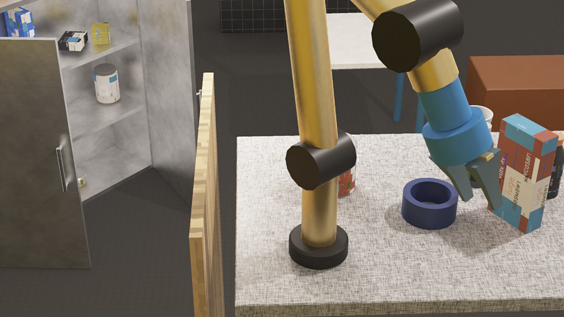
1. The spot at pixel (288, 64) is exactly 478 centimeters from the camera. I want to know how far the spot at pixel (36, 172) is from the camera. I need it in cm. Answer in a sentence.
Relative to the camera, the spot at pixel (36, 172) sits at a depth of 305 centimeters.
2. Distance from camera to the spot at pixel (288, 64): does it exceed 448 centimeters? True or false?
True.
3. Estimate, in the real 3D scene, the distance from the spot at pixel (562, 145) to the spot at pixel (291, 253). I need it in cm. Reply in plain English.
Straight-line distance, the spot at pixel (562, 145) to the spot at pixel (291, 253): 69 centimeters.
